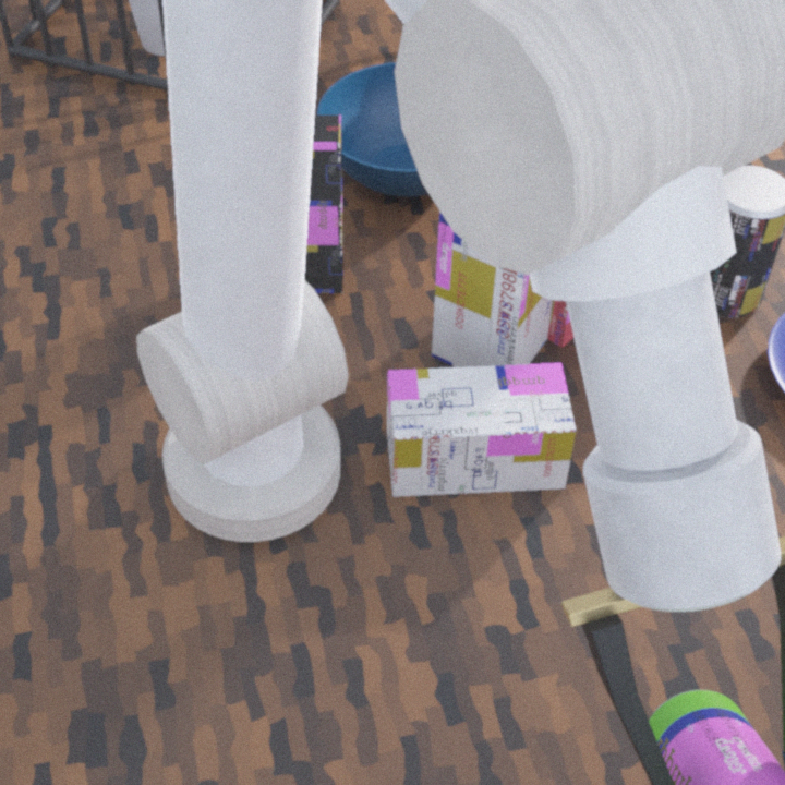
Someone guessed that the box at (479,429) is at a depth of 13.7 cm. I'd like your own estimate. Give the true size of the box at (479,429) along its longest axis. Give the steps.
Distance ~ 92.7 cm
Edges: (387, 433), (573, 425)
Size in pixels = sqrt((573 - 387)**2 + (433 - 425)**2) = 186 px
Focal length ~ 1260 px
Actual size = distance * size in pixels / focal length = 92.7 * 186 / 1260 = 13.7 cm
